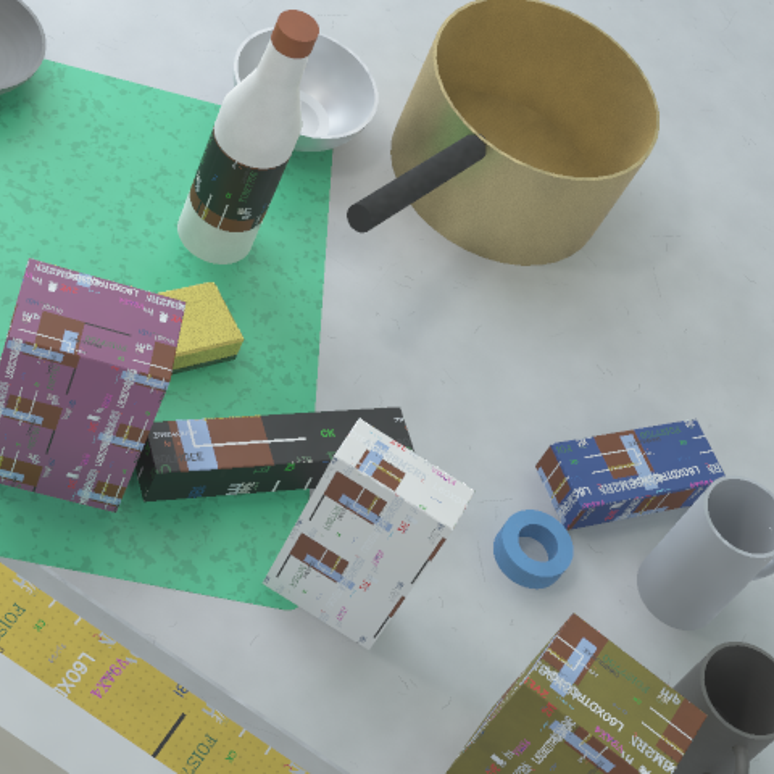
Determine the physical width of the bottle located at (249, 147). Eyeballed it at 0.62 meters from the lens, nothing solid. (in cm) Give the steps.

Depth ≈ 132.2 cm
Endpoints: (217, 121), (291, 151)
Apparent size = √((291 − 217)² + (151 − 121)²) = 80 px
Focal length ≈ 1840 px
True size = depth × apparent size ÷ focal length = 132.2 × 80 ÷ 1840 = 5.7 cm
